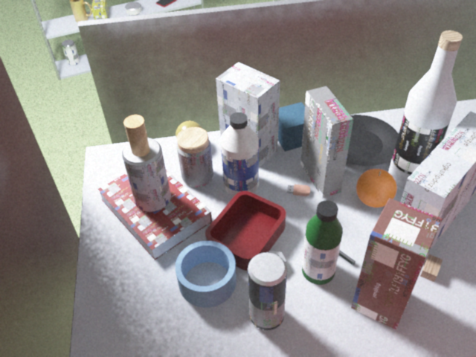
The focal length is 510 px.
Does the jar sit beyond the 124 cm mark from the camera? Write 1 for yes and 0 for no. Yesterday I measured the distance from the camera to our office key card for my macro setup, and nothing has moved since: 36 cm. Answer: 0
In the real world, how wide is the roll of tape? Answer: 9 cm
